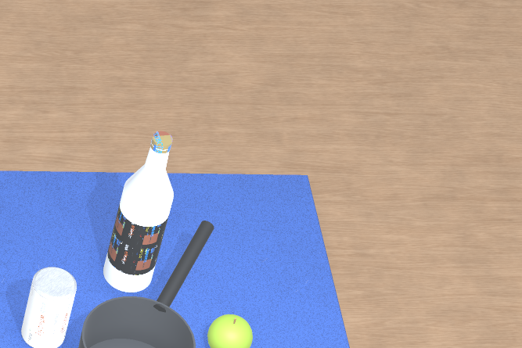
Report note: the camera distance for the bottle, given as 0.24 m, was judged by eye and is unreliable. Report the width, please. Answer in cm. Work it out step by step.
Distance ≈ 465.7 cm
Endpoints: (119, 205), (167, 217)
Apparent span = √((167 − 119)² + (217 − 205)²) = 49 px
Focal length ≈ 3120 px
True span = distance × apparent span ÷ focal length = 465.7 × 49 ÷ 3120 = 7.3 cm
